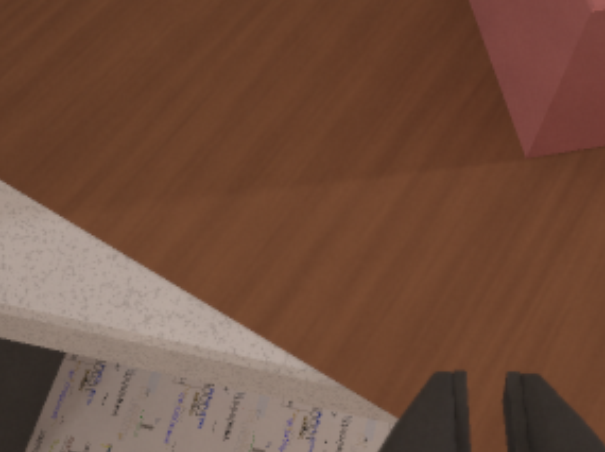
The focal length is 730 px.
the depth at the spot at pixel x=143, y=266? 20 centimeters
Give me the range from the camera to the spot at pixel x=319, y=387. 19 centimeters
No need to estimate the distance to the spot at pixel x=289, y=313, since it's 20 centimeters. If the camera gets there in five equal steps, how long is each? 4 centimeters
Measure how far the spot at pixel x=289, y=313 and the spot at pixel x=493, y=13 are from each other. 12 centimeters
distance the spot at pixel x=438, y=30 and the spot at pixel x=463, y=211 7 centimeters
